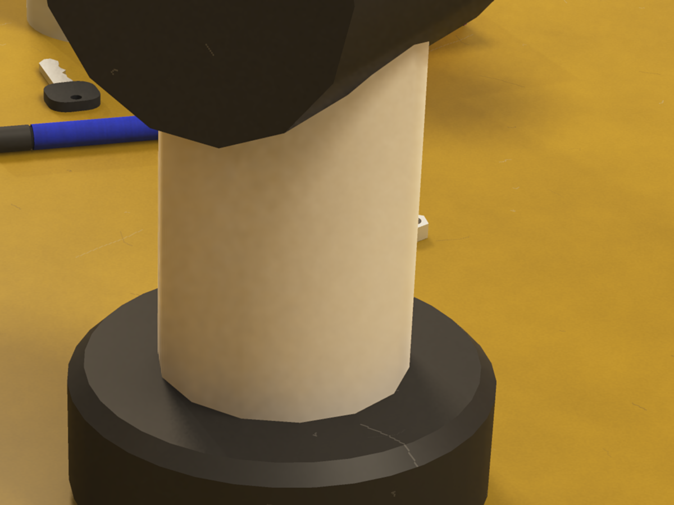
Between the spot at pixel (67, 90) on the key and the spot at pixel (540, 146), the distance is 16.3cm.
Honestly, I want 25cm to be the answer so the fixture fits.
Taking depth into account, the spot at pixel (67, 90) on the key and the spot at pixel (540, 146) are 16.3cm apart.
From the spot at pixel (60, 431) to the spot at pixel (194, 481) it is 8.4cm.
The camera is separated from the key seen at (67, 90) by 76cm.
